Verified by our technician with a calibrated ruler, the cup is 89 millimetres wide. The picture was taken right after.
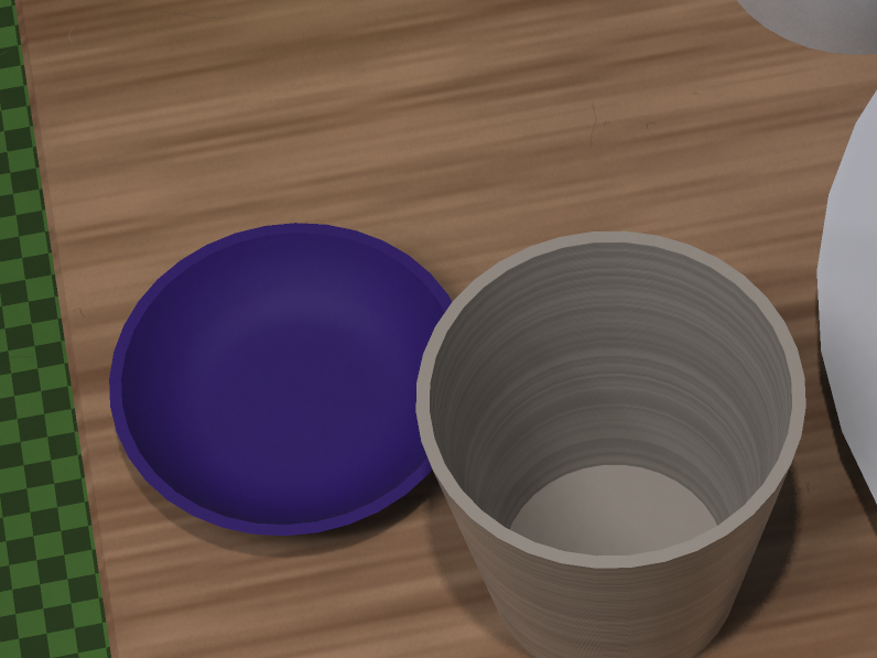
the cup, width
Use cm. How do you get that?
Real size: about 8.9 cm (as stated)
Answer: 8.9 cm
